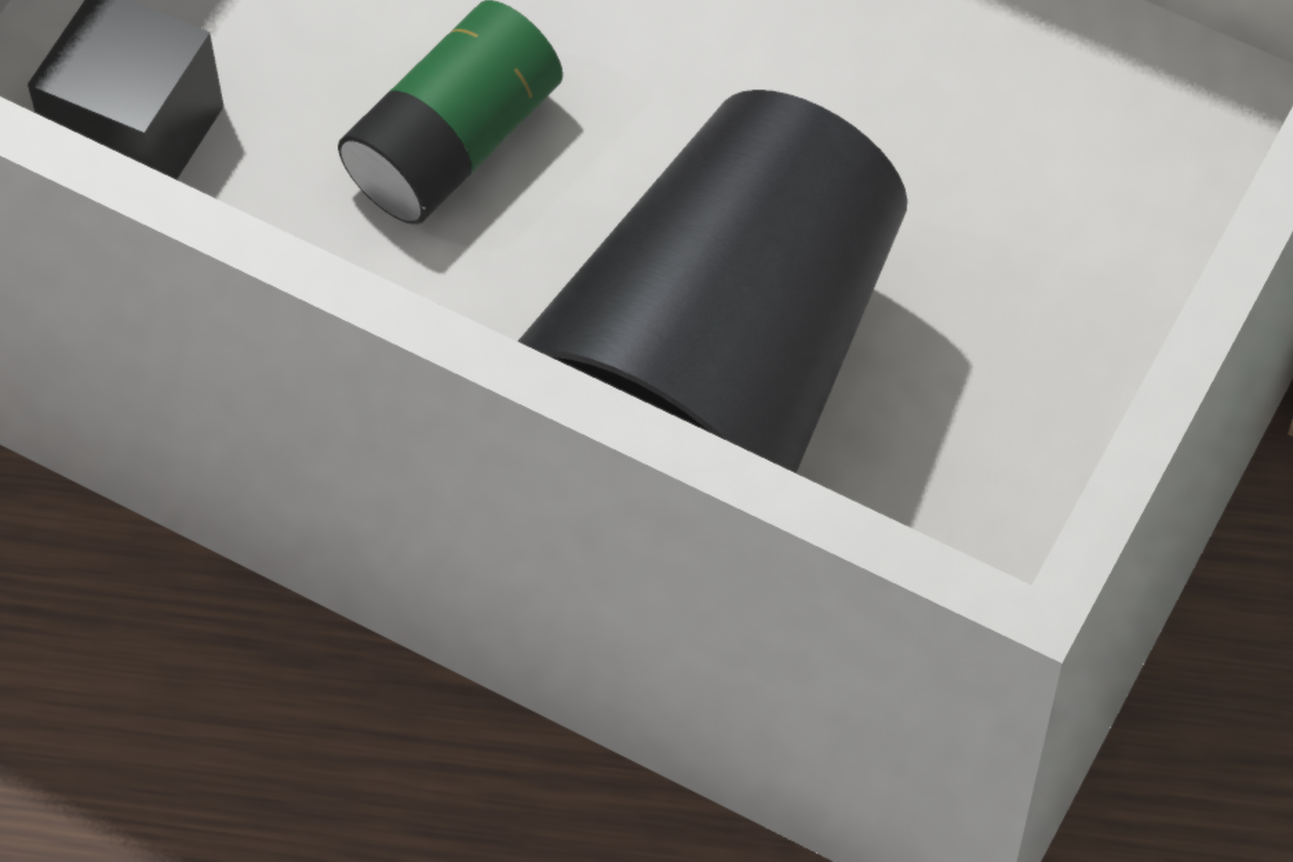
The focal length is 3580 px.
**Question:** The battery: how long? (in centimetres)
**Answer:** 6.8 centimeters

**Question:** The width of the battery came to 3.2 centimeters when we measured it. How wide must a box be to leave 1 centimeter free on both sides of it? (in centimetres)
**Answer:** 5.2 centimeters

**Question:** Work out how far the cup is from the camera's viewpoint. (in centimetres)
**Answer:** 91.7 centimeters

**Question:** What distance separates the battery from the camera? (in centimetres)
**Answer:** 99.8 centimeters

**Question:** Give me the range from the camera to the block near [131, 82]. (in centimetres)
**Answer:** 99.5 centimeters

